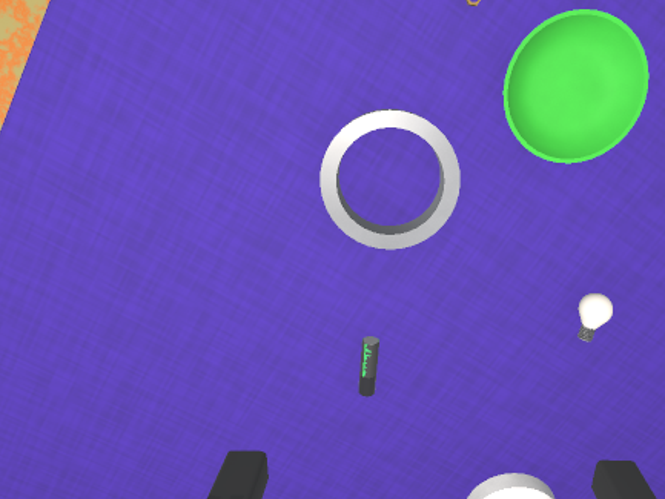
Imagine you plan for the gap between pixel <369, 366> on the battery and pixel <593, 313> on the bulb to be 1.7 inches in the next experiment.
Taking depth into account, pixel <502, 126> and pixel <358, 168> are 4.3 inches apart.
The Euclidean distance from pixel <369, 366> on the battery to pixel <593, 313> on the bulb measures 7.2 inches.
